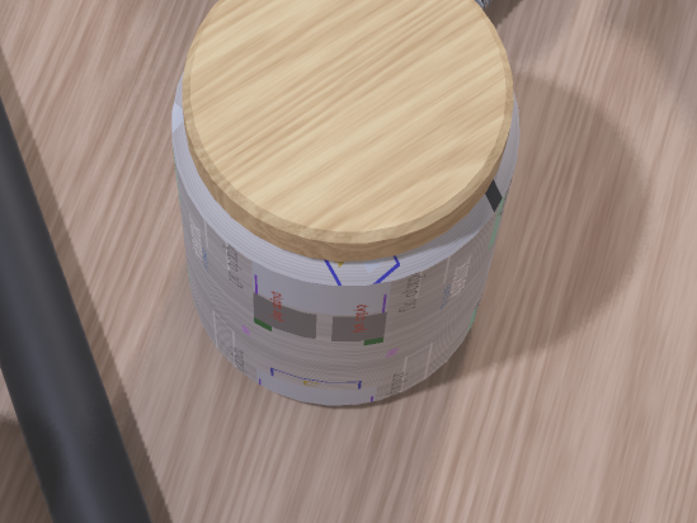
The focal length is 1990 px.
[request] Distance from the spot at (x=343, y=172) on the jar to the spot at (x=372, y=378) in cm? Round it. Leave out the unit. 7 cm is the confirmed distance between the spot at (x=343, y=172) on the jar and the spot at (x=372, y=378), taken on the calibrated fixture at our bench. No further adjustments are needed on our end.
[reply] 7
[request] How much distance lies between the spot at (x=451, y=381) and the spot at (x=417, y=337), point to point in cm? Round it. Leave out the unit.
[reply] 4
